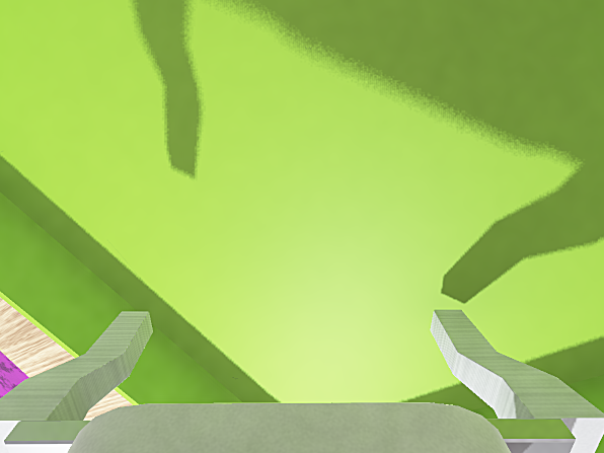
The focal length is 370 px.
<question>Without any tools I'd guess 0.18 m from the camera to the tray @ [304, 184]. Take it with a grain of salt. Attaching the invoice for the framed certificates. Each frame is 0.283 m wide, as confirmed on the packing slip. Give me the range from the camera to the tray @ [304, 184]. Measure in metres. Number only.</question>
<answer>0.132</answer>
